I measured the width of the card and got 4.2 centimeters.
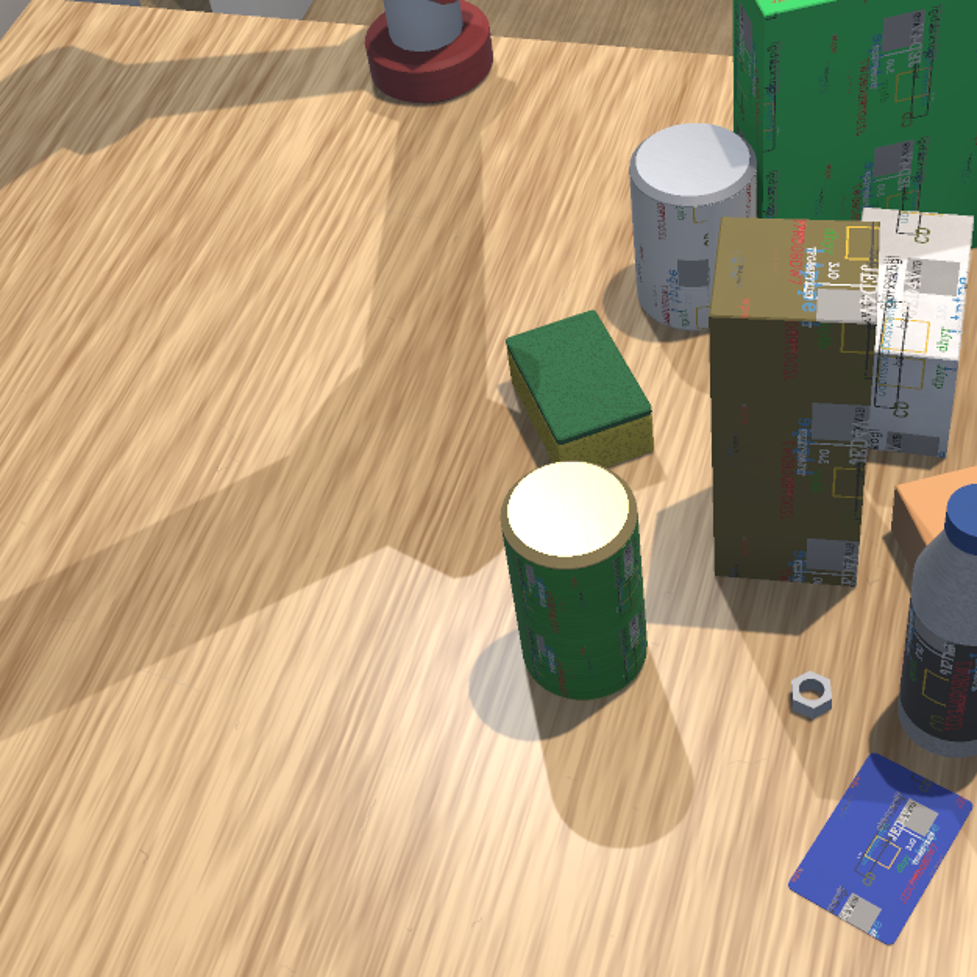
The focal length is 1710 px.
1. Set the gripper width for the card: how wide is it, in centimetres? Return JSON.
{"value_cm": 4.2}
